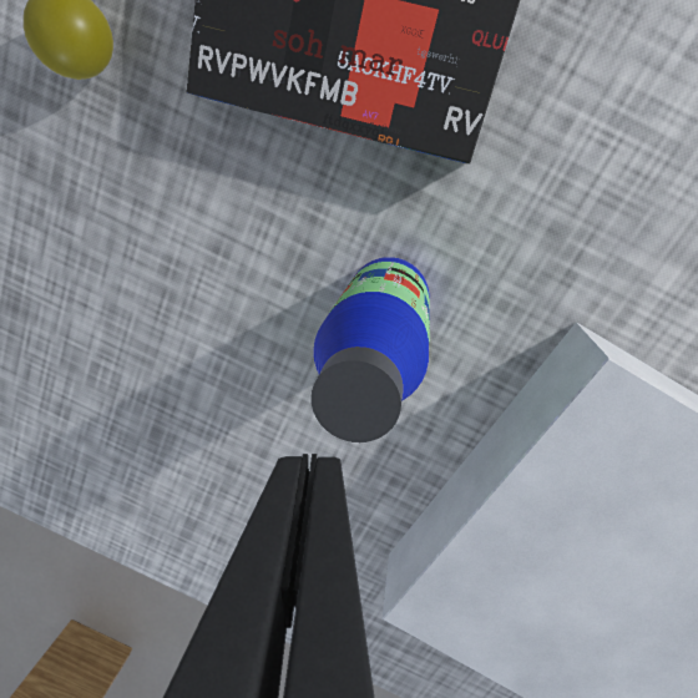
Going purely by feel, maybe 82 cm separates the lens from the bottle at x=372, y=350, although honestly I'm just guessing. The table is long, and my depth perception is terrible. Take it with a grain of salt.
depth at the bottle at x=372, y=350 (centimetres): 16.8
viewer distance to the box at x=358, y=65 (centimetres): 23
